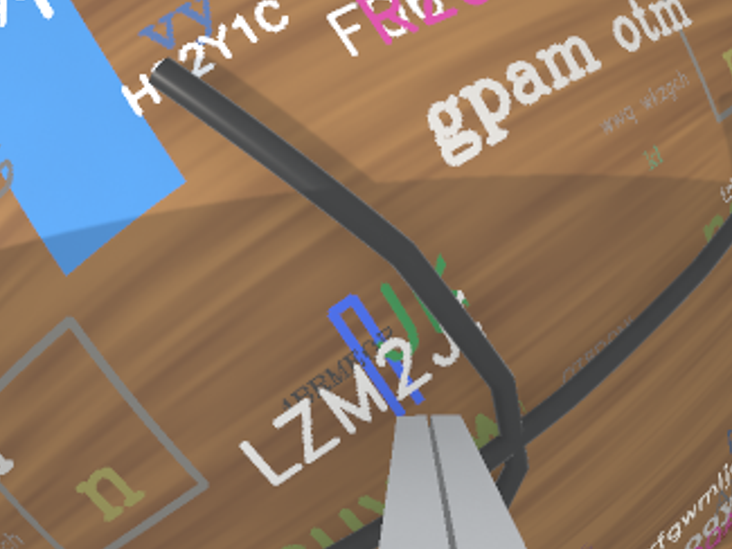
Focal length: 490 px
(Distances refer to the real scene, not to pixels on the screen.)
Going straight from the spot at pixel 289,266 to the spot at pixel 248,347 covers 1.7 cm.
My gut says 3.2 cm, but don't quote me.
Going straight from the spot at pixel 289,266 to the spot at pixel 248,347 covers 1.7 cm.
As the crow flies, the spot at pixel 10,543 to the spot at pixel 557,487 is 14.1 cm.
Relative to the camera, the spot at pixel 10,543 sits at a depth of 8.1 cm.
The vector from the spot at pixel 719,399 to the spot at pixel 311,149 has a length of 14.5 cm.
